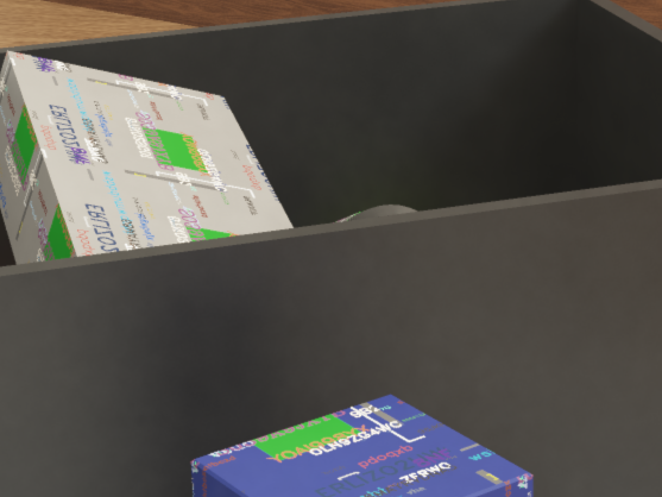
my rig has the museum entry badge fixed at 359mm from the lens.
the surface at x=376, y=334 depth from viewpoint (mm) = 657
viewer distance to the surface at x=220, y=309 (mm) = 639
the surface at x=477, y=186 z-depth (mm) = 932
